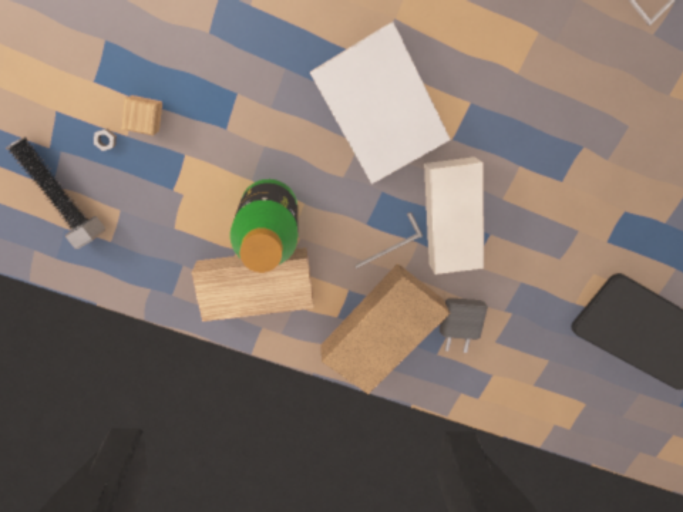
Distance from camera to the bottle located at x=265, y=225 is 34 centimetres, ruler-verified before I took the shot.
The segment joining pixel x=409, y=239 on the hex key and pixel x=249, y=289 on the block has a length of 13.2 centimetres.
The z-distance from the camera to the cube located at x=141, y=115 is 37 centimetres.
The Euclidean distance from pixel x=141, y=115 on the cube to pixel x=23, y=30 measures 9.9 centimetres.
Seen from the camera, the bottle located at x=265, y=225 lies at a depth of 34 centimetres.
